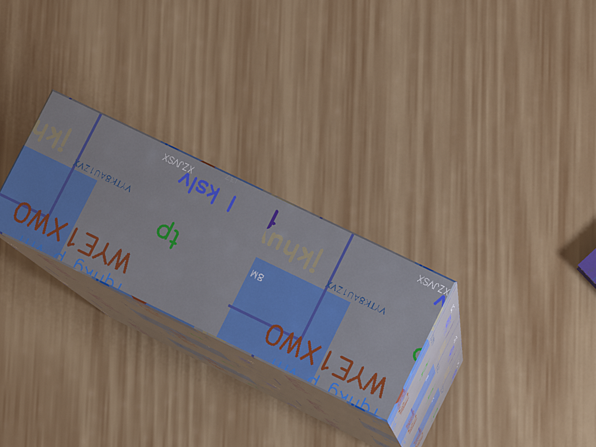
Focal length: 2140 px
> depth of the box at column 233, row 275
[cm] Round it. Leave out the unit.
84
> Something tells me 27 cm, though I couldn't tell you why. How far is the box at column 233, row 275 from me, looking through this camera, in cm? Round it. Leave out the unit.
84
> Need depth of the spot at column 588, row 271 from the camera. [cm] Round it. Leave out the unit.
112
